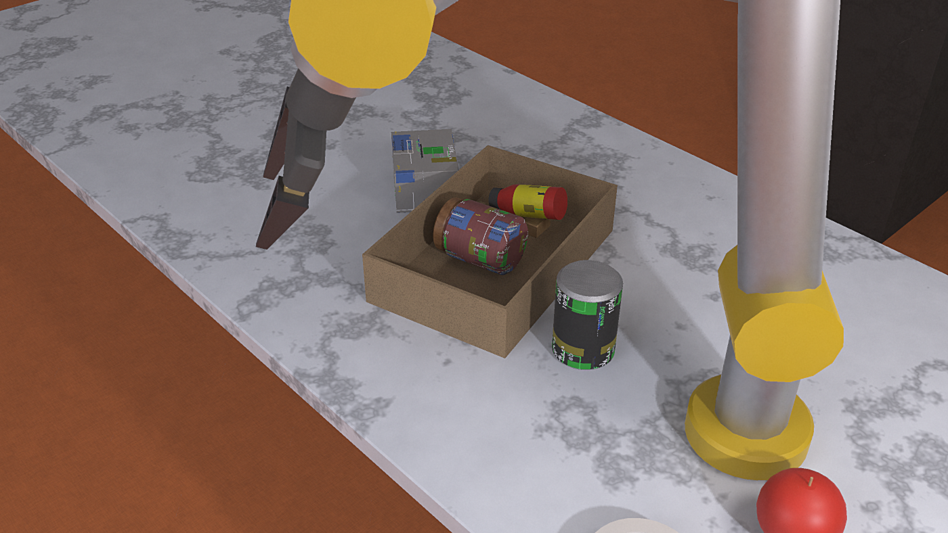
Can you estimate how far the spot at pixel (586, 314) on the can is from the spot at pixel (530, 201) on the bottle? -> 264 millimetres
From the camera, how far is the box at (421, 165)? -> 1371 millimetres
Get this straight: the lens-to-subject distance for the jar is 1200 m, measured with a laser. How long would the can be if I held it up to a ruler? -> 126 millimetres
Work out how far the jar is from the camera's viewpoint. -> I think there's been a mix-up: it looks like 1238 millimetres, not 1200 m.
